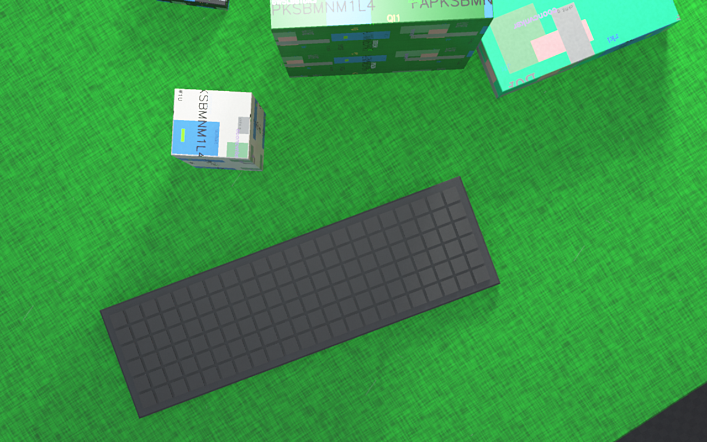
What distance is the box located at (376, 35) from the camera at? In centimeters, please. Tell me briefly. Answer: The camera is 116 centimetres from the box located at (376, 35).
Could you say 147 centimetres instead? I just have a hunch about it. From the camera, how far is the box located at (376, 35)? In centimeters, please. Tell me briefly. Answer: Around 116 centimetres.
